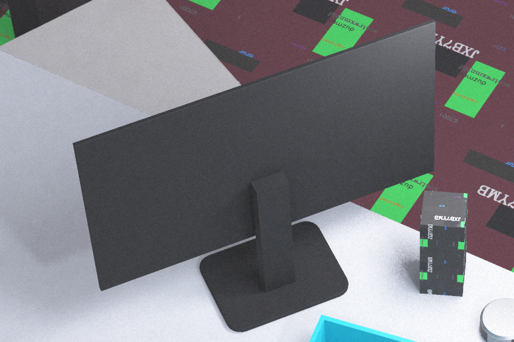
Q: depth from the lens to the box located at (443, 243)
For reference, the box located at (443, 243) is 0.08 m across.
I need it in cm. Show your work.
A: Actual size = 8.0 cm (as stated)
Edges: (420, 242), (466, 244)
Size in pixels = sqrt((466 - 420)^2 + (244 - 242)^2) = 46 px
Focal length ≈ 2300 px
Distance from the camera = focal length * actual size / size in pixels = 2300 * 8.0 / 46 = 400.0 cm
